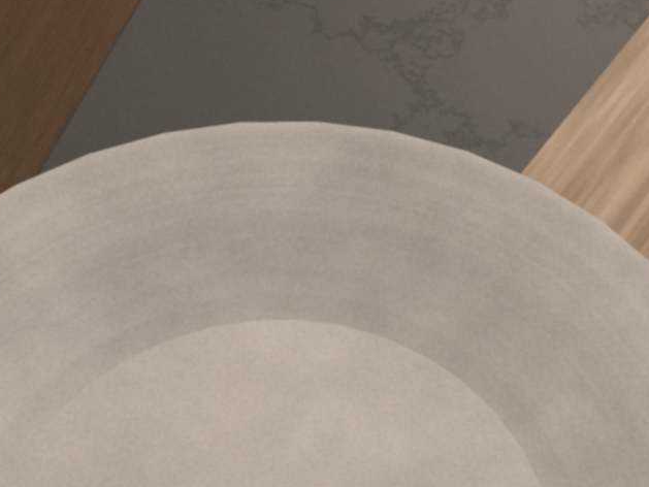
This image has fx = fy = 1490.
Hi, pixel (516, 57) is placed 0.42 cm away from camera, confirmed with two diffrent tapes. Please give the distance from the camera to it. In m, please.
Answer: Roughly 0.419 meters. The 0.42 cm figure must have the wrong number or unit.
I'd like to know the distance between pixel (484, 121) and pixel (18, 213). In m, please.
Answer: 0.127 meters
